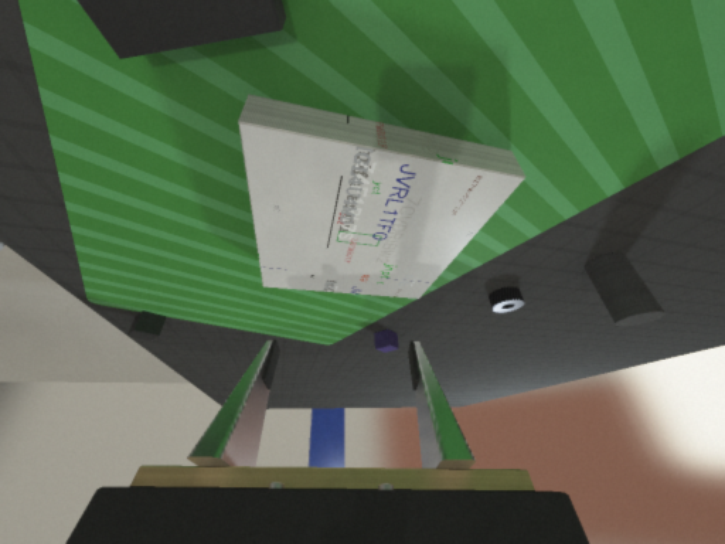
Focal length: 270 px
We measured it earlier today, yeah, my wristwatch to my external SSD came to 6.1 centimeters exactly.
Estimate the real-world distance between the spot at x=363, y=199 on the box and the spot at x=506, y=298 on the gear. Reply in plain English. approx 24.2 centimeters
